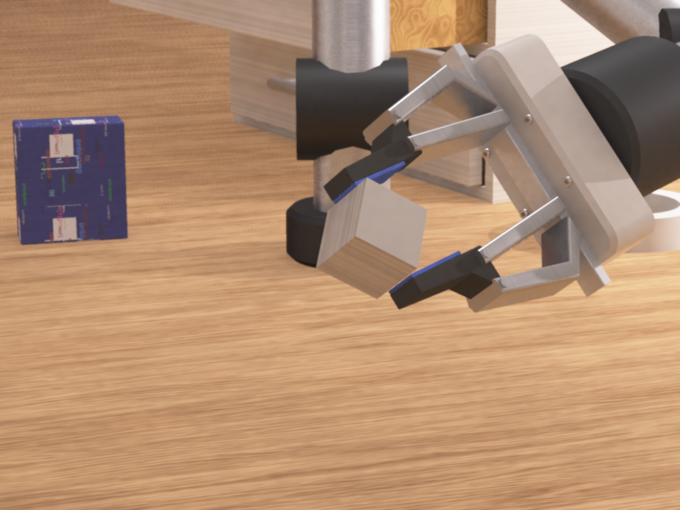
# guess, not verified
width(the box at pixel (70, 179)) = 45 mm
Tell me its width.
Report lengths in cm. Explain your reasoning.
Depth ≈ 131.6 cm
Opposite edges: (15, 182), (125, 177)
Apparent size = √((125 − 15)² + (182 − 177)²) = 110 px
Focal length ≈ 1880 px
Physical size = depth × apparent size ÷ focal length = 131.6 × 110 ÷ 1880 = 7.7 cm
